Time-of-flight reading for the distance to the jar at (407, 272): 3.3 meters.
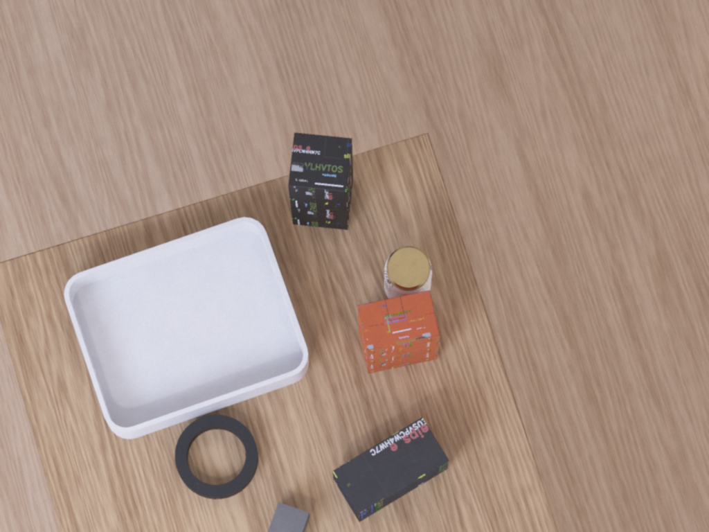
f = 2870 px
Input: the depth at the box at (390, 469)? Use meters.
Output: 3.29 meters
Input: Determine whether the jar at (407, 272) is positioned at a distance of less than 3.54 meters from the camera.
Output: Yes
